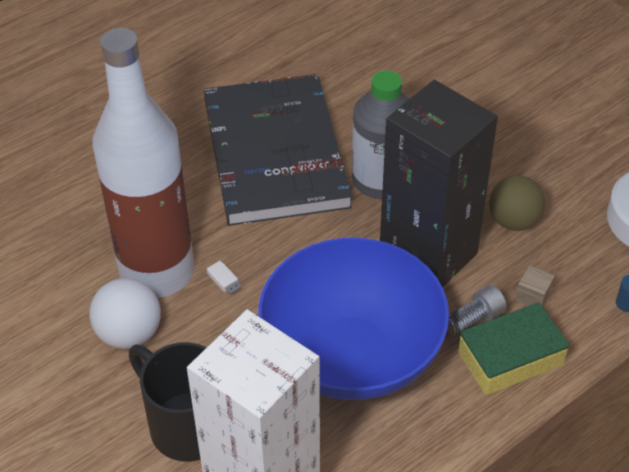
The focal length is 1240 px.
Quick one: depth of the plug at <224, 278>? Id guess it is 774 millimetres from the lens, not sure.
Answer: 1232 millimetres.
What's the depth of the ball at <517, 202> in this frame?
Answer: 1240 millimetres.
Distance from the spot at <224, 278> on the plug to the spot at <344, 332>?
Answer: 134 millimetres.
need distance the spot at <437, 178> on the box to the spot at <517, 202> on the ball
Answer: 160 millimetres.
